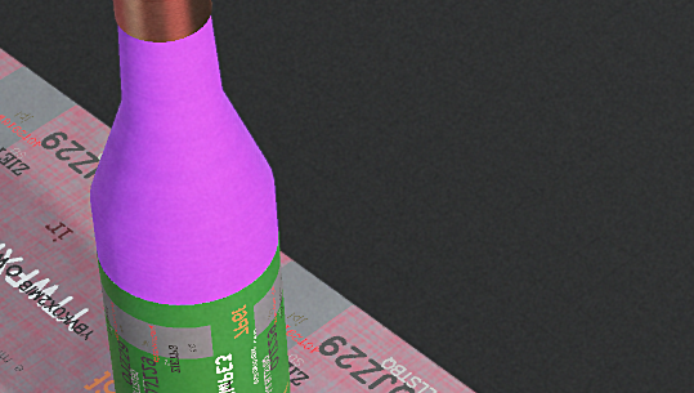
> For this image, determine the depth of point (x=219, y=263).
Around 103.4 cm
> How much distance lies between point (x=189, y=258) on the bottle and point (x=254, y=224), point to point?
Around 2.4 cm
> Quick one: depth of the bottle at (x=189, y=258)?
Around 102.9 cm
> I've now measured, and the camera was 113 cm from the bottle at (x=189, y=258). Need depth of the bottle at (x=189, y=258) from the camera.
113 cm
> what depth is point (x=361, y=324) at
Around 131.1 cm
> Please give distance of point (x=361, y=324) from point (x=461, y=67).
Around 143.1 cm
